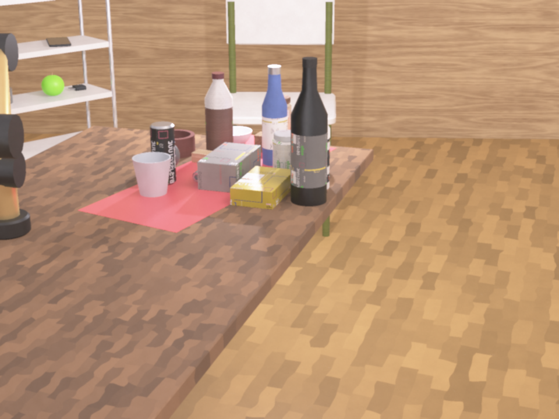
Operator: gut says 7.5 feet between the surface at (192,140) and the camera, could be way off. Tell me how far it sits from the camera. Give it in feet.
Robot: 7.4
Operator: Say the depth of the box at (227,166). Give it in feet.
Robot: 6.5
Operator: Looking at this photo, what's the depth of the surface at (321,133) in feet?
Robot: 6.1
